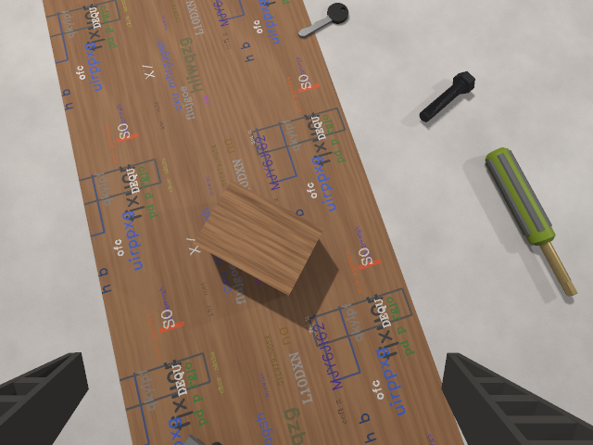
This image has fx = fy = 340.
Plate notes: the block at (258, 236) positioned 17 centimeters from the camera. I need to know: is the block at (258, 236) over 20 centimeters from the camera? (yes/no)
no
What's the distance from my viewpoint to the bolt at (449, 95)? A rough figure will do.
The depth is 21 centimeters.
